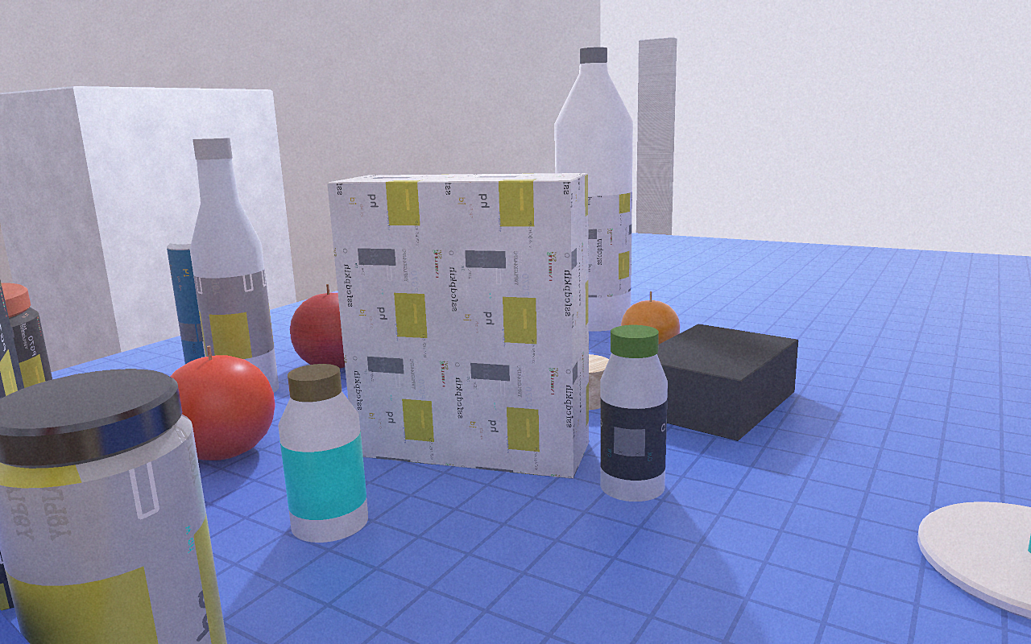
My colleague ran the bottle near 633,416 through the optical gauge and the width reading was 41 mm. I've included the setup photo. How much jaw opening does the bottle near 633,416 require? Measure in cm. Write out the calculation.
Real size ≈ 4.1 cm (your figure)
No estimate is needed, so the answer is 4.1 cm.
